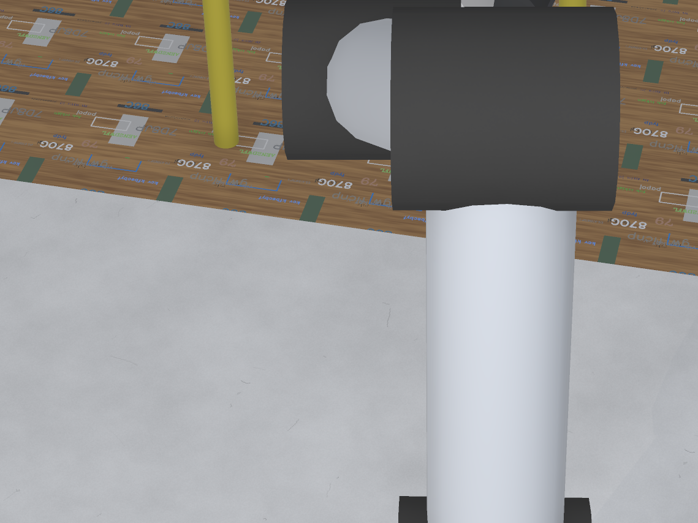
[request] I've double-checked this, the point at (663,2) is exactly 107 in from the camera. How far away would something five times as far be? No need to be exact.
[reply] 535 in
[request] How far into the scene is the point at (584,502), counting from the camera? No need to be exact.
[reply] 36 in
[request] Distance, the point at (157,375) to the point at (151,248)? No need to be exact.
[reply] 4 in
